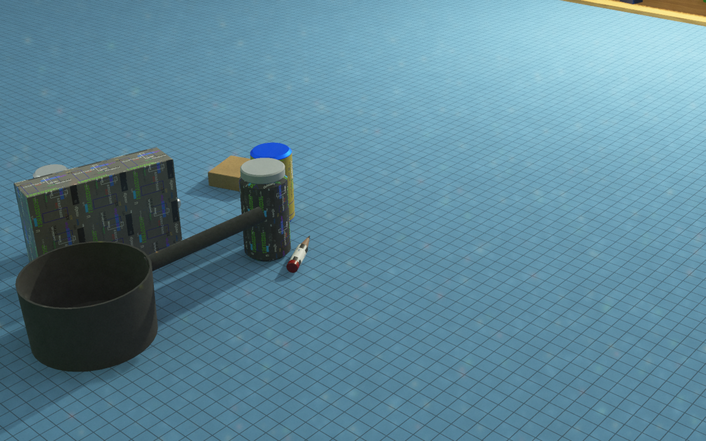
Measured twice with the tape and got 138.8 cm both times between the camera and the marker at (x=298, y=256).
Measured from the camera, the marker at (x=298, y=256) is 138.8 cm away.
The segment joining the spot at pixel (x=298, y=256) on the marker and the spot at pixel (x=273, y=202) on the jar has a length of 9.1 cm.
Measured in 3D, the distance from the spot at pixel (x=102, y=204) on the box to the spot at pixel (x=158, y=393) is 32.5 cm.
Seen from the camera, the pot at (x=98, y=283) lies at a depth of 129.9 cm.
